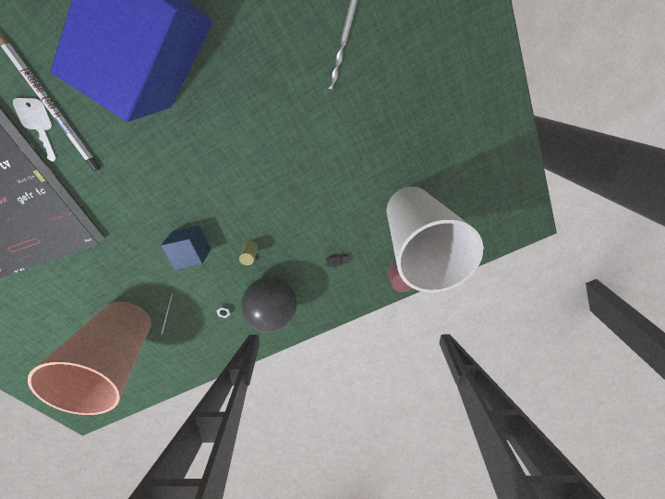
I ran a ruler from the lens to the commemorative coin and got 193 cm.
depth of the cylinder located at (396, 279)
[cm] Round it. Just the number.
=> 38
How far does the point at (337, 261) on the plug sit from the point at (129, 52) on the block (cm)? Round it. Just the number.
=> 27
